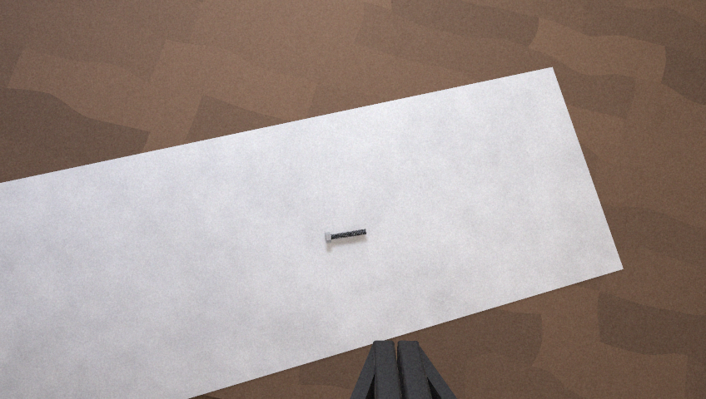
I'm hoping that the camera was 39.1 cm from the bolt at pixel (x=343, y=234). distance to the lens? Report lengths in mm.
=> 398 mm
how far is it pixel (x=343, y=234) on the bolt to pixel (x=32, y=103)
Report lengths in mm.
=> 326 mm
